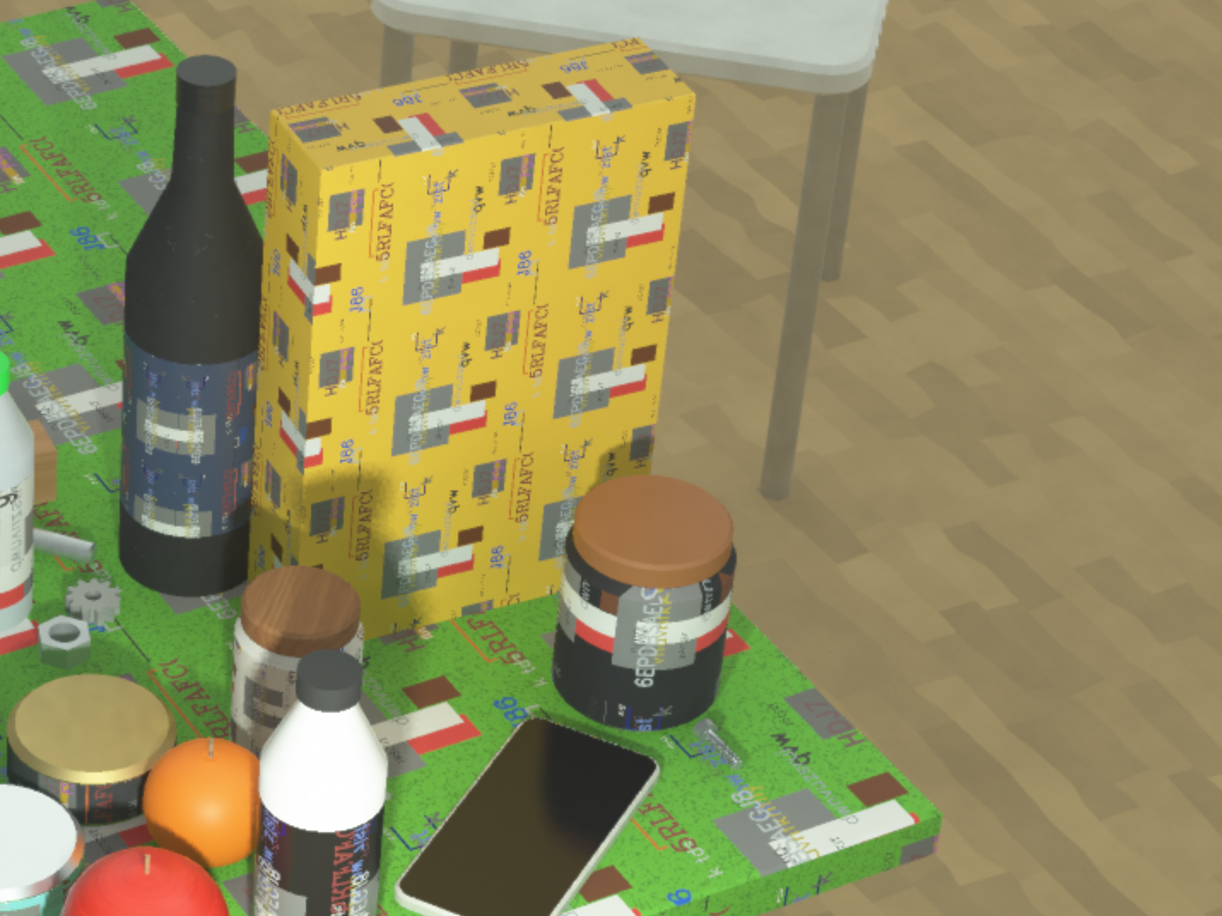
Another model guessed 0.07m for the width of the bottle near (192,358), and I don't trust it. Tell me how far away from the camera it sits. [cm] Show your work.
Physical size ≈ 6.9 cm
Edge pixels: (123, 323), (258, 327)
Size in the image = sqrt((258 - 123)^2 + (327 - 323)^2) = 135 px
Focal length ≈ 4140 px
Distance from the camera = focal length * physical size / size in the image = 4140 * 6.9 / 135 = 211.6 cm
